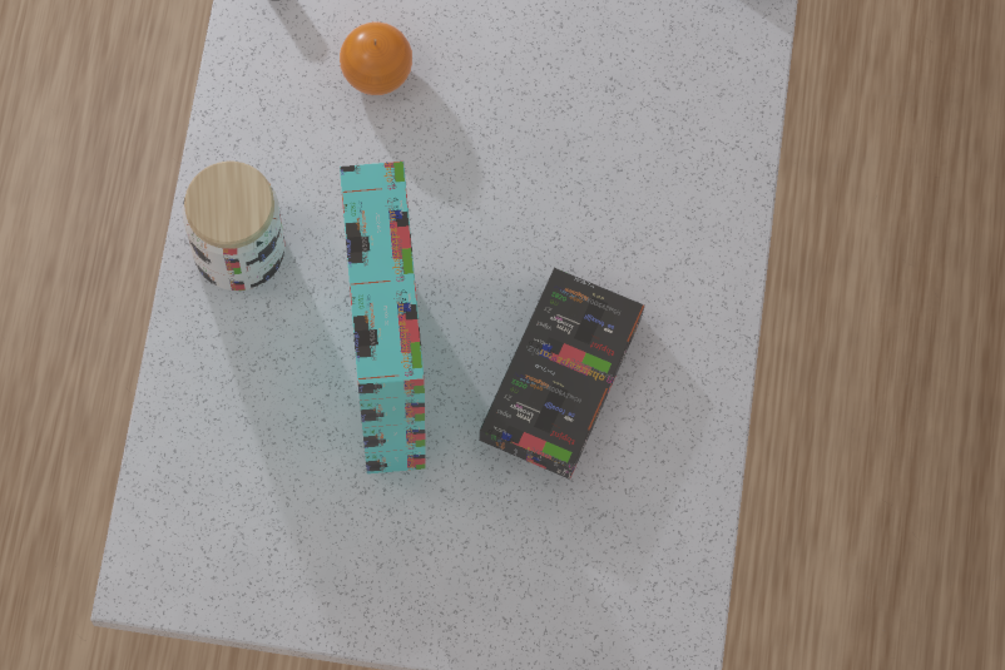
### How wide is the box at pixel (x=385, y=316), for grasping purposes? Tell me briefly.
Looks like 0.05 m.

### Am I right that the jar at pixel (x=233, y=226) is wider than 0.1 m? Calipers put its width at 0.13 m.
yes

